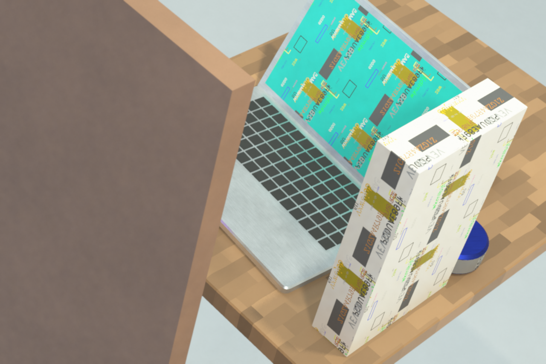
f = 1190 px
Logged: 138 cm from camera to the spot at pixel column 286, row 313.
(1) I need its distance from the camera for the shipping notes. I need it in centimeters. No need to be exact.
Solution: It's 138 cm.
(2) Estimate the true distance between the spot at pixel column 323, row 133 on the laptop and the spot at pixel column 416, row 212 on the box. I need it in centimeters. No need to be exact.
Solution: It comes to 39 cm.
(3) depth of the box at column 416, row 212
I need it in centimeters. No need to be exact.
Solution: Depth: 122 cm.
